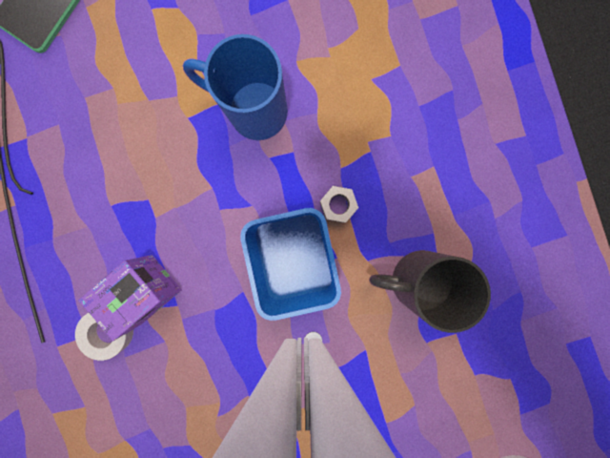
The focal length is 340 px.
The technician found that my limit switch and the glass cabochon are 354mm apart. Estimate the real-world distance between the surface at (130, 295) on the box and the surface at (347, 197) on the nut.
approx. 256mm
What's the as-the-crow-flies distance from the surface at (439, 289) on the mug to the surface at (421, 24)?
approx. 322mm
